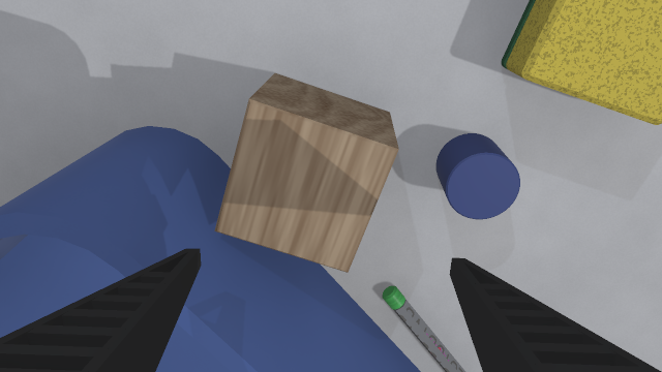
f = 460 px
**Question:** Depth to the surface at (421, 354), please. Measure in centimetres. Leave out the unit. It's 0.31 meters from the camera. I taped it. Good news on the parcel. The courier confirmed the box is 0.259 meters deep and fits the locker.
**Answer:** 31

